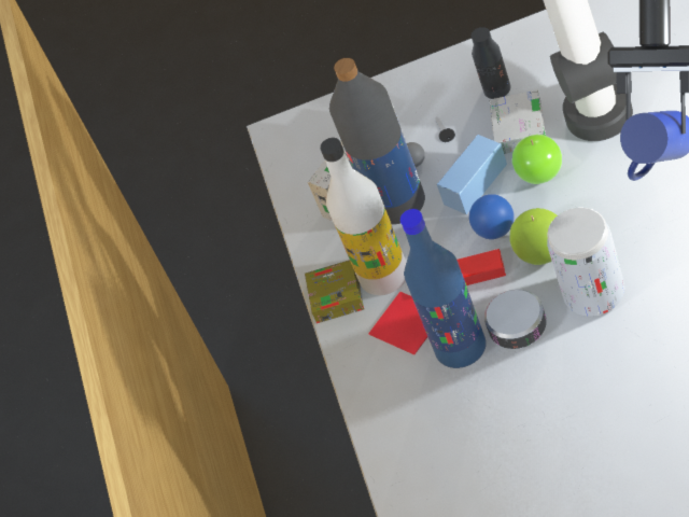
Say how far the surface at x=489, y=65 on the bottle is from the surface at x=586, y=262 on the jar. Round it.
Between the surface at x=489, y=65 on the bottle and the surface at x=586, y=262 on the jar, the distance is 0.5 m.

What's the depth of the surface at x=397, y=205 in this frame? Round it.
The range from the camera to the surface at x=397, y=205 is 3.1 m.

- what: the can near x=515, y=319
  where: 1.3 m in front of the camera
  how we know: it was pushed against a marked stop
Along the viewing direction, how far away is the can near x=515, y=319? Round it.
Seen from the camera, the can near x=515, y=319 lies at a depth of 1.3 m.

